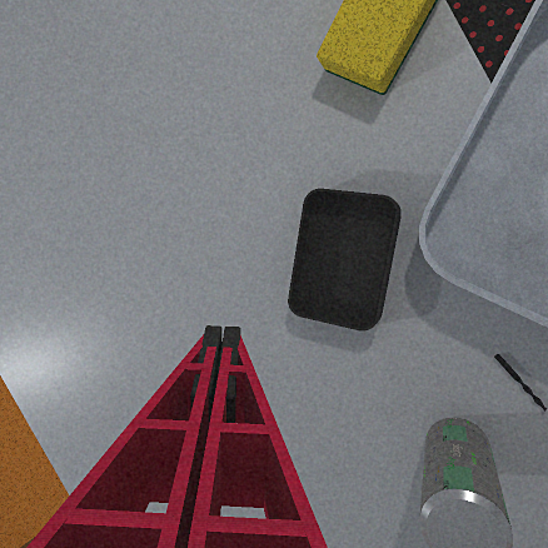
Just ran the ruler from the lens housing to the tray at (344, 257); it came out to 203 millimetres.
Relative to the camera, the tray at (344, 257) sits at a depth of 203 millimetres.
